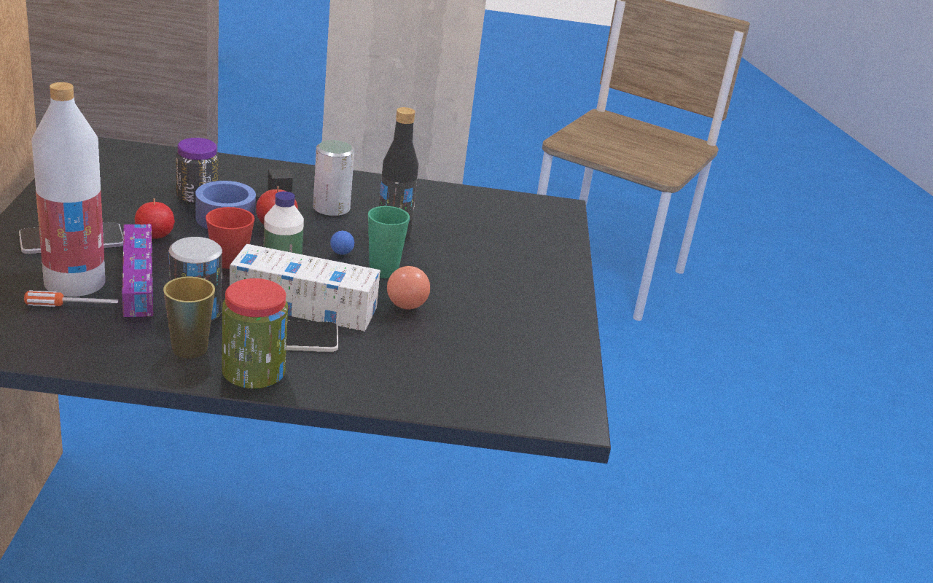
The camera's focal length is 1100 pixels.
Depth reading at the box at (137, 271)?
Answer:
1.64 meters, roughly.
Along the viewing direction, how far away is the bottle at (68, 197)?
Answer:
1.55 meters or so.
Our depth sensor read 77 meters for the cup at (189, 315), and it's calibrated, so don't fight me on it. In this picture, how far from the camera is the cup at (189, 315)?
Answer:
I think there's been a mix-up: it looks like 1.49 meters, not 77 meters.
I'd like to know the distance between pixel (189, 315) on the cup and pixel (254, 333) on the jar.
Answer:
roughly 0.11 meters
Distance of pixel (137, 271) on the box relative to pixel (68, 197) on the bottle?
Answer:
Close to 0.15 meters.
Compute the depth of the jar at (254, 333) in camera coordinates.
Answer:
The jar at (254, 333) sits about 1.44 meters away.
